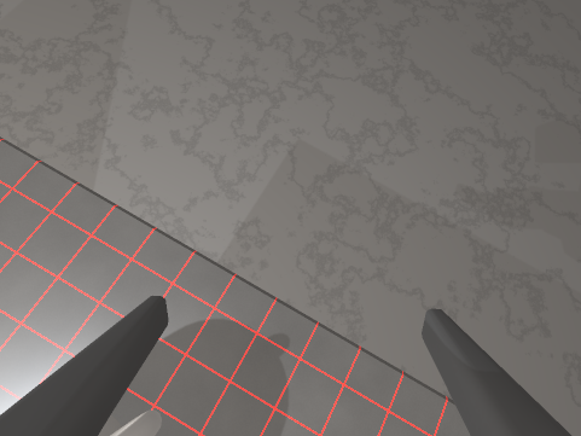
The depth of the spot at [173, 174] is 90.5 centimeters.
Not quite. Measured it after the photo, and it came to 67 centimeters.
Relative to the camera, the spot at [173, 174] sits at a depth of 67 centimeters.
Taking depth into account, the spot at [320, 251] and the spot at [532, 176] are 53.4 centimeters apart.
